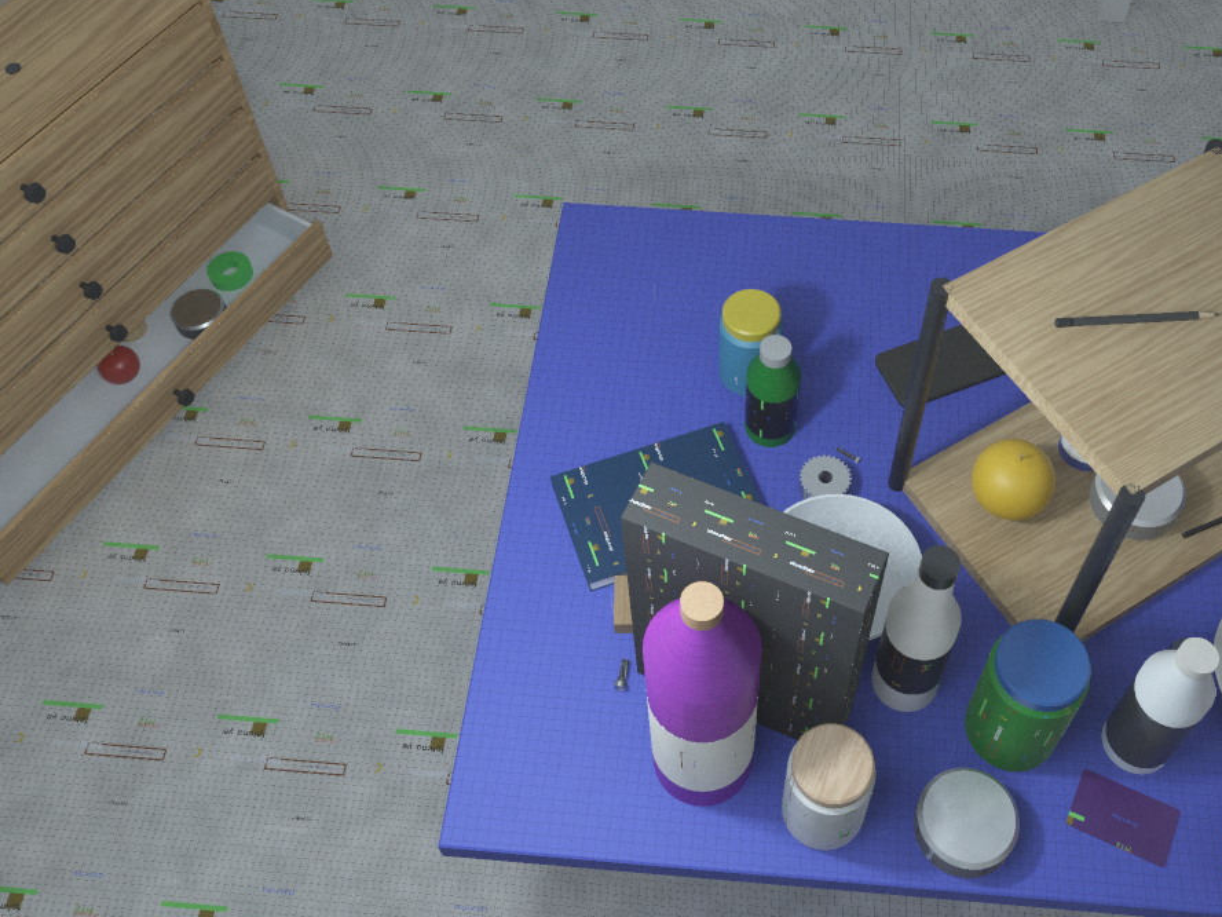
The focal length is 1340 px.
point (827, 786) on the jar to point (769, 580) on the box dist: 19.5 centimeters
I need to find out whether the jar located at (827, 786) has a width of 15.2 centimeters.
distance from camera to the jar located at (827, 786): 104.4 centimeters
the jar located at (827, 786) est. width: 6.6 centimeters
